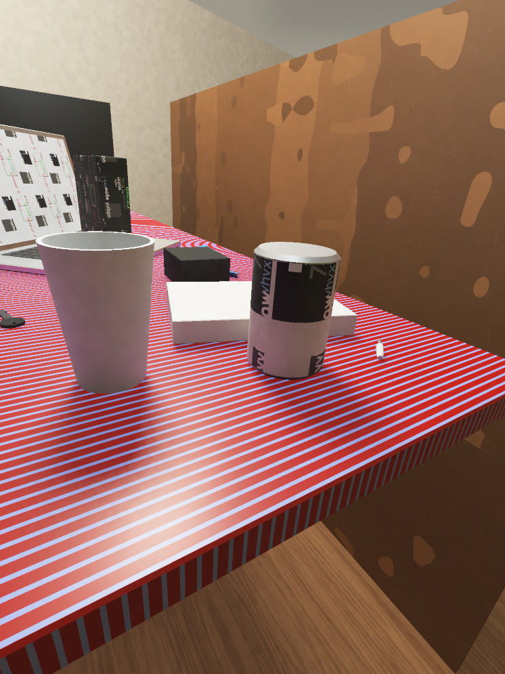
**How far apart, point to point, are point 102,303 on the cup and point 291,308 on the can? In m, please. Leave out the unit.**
0.141

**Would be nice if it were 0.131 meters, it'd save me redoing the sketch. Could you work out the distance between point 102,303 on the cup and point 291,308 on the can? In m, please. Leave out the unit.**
0.141

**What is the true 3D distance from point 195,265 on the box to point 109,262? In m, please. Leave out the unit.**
0.307

